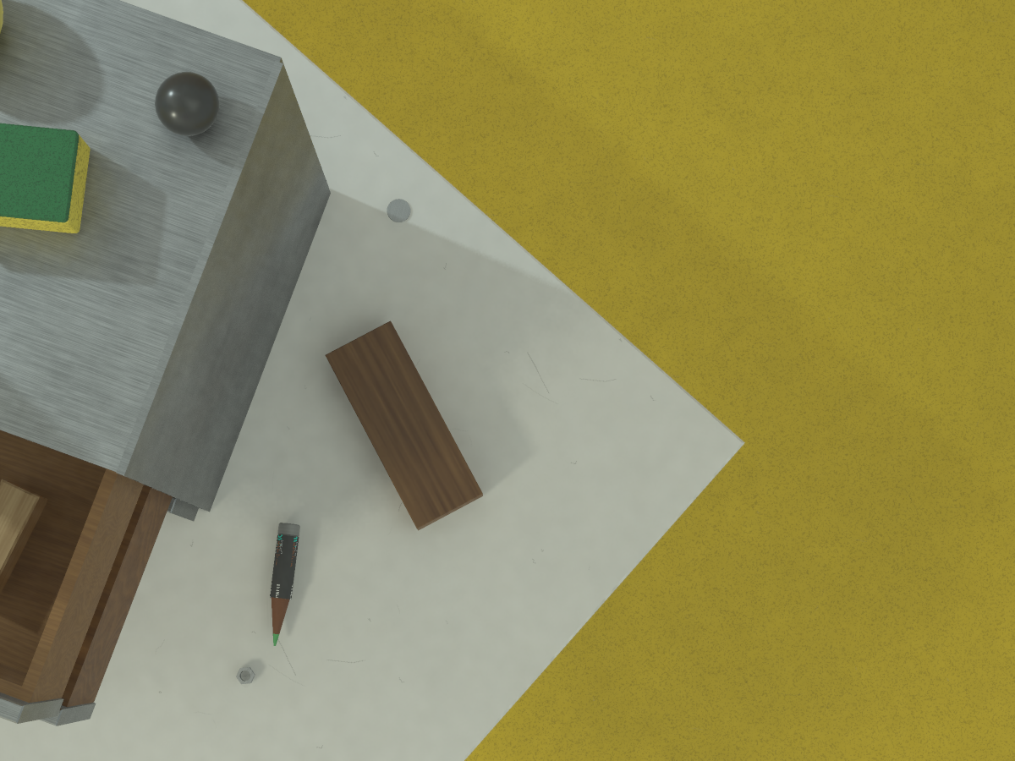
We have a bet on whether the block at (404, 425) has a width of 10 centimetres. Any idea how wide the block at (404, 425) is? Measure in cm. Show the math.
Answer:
Distance from the camera ≈ 156.9 cm
Edges: (371, 442), (436, 408)
Size in pixels = sqrt((436 - 371)^2 + (442 - 408)^2) = 73 px
Focal length ≈ 1970 px
Physical size = distance from the camera * size in pixels / focal length = 156.9 * 73 / 1970 = 5.8 cm
